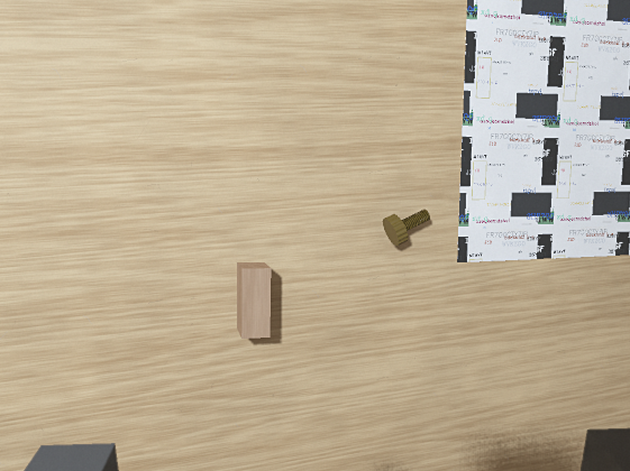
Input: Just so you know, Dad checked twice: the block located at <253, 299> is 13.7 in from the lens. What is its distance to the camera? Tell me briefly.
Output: The distance from the camera to the block located at <253, 299> is 13.7 in.
